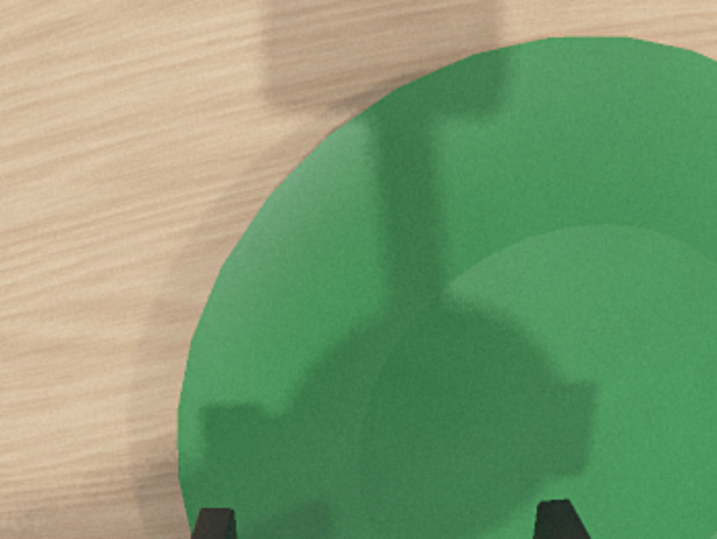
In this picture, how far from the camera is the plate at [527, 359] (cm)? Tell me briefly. The camera is 19.6 cm from the plate at [527, 359].
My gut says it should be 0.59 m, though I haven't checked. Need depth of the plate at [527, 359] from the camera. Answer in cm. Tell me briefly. 19.6 cm.
